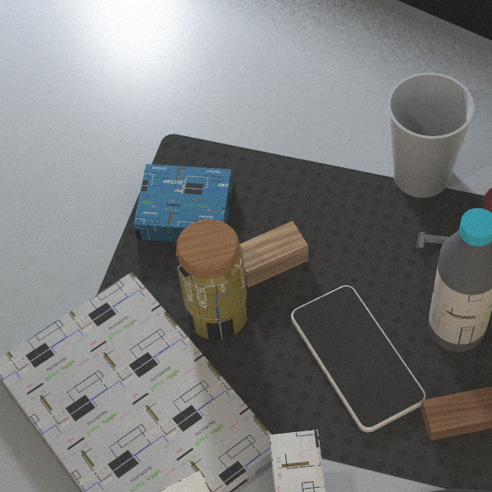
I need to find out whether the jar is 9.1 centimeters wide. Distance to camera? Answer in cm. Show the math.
Actual size ≈ 5.8 cm
Endpoints: (180, 284), (244, 274)
Size in the image = √((244 − 180)² + (284 − 274)²) = 65 px
Focal length ≈ 1120 px
Depth = focal length × actual size ÷ size in the image = 1120 × 5.8 ÷ 65 = 99.9 cm
